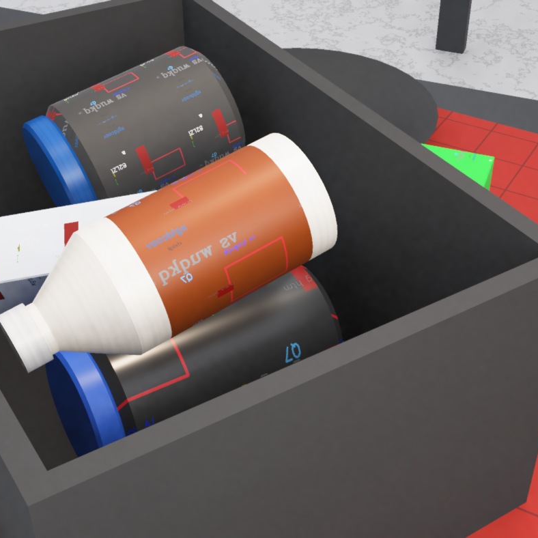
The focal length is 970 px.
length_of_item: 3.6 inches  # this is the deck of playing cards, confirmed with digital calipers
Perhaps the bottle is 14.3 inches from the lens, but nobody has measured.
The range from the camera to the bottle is 17.6 inches.
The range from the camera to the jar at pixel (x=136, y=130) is 22.2 inches.
